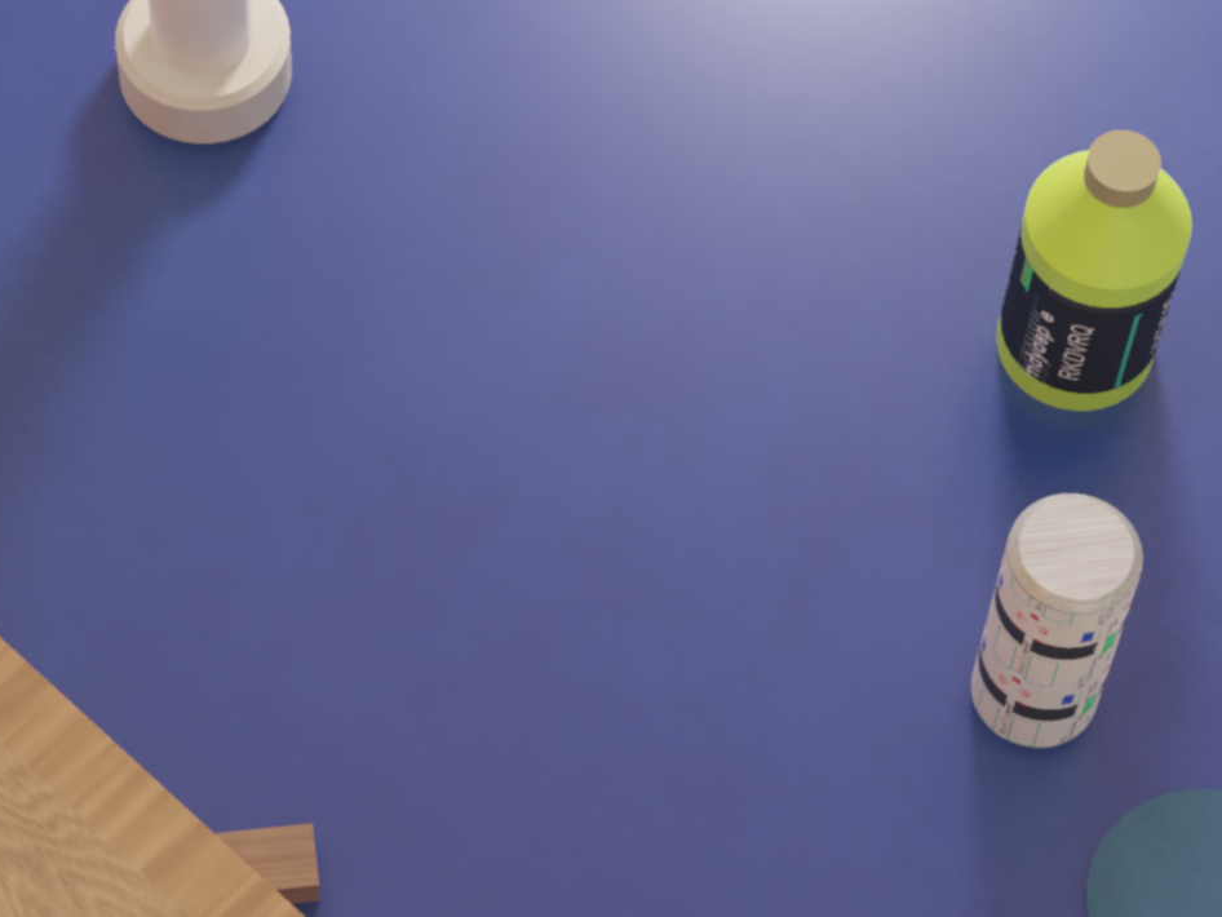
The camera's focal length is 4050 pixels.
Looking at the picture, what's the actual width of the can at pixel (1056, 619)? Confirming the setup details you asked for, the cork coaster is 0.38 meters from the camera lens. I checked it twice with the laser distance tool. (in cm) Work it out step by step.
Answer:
Depth ≈ 161.6 cm
Opposite edges: (991, 603), (1118, 637)
Apparent span = √((1118 - 991)² + (637 - 603)²) = 131 px
Actual span = depth · apparent span / focal length = 161.6 · 131 / 4050 = 5.2 cm
